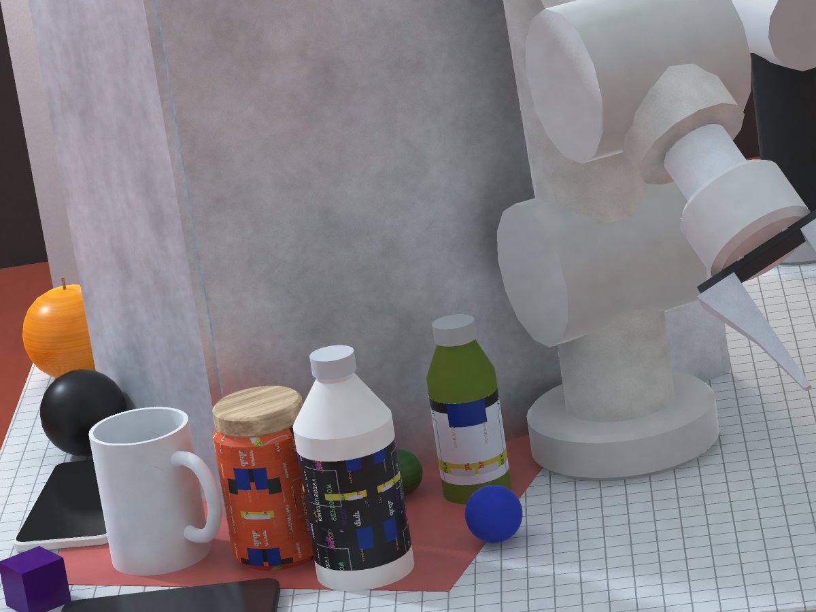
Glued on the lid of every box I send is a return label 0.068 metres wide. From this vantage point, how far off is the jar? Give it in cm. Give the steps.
Real size ~ 12.7 cm
Edges: (255, 386), (268, 570)
Size in the image = sqrt((268 - 255)**2 + (570 - 386)**2) = 184 px
Focal length ~ 3370 px
Distance = focal length * real size / size in the image = 3370 * 12.7 / 184 = 232.6 cm
